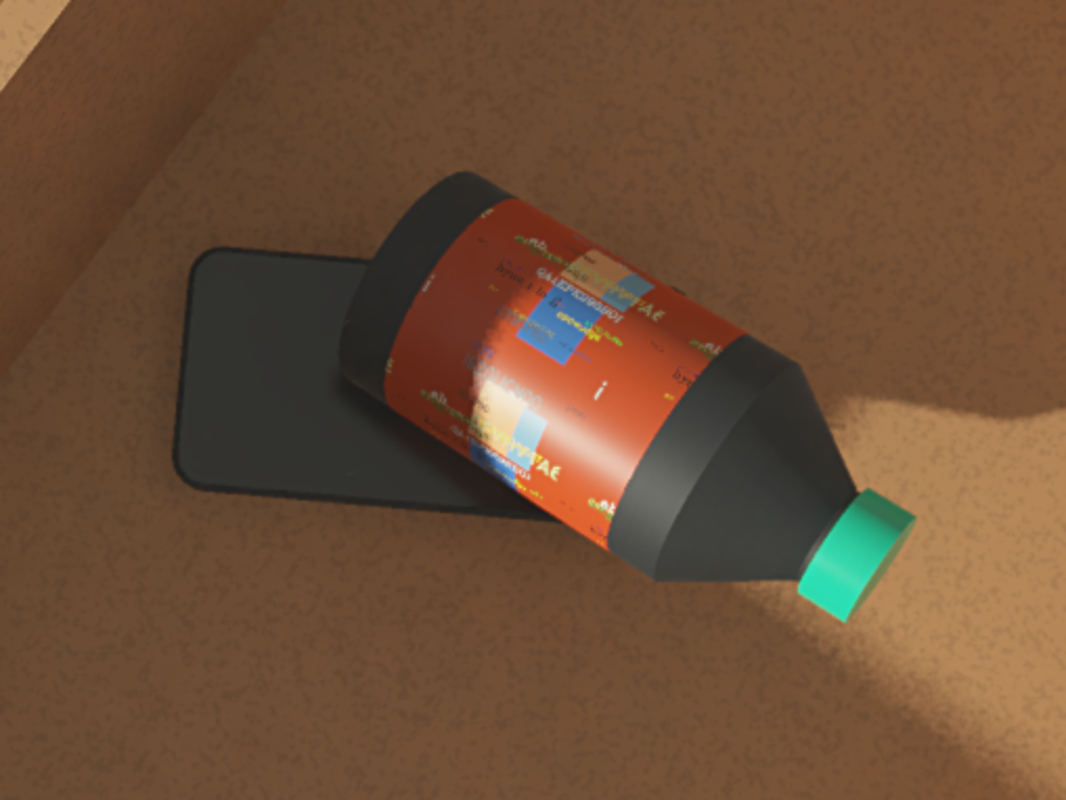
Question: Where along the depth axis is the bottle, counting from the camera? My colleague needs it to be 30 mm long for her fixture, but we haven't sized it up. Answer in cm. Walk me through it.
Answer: True size ≈ 14.1 cm
Edge pixels: (382, 247), (882, 573)
Apparent size = √((882 - 382)² + (573 - 247)²) = 597 px
Focal length ≈ 1850 px
Depth = focal length · true size / apparent size = 1850 · 14.1 / 597 = 43.7 cm
